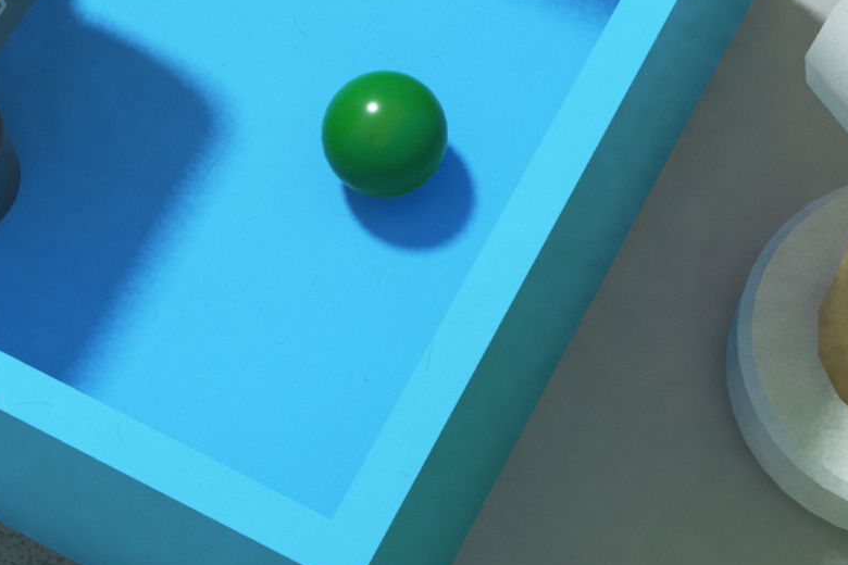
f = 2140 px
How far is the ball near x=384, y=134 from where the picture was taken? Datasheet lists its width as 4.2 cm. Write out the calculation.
True span = 4.2 cm (your figure)
Opposite edges: (339, 178), (428, 89)
Span in the image = √((428 − 339)² + (178 − 89)²) = 126 px
Distance from the camera = focal length × true span ÷ span in the image = 2140 × 4.2 ÷ 126 = 71.3 cm
